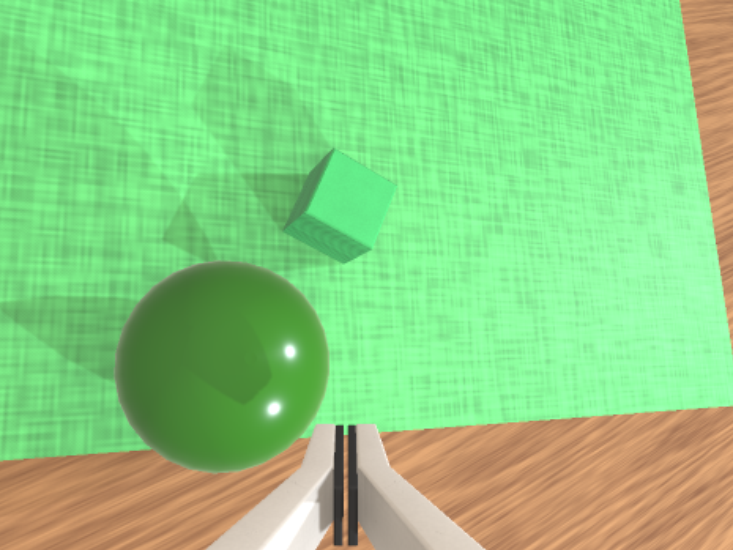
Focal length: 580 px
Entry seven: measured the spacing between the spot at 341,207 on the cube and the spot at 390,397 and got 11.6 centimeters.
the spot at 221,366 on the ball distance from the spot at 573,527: 28 centimeters
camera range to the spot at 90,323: 28.1 centimeters
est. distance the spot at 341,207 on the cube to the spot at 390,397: 11.6 centimeters
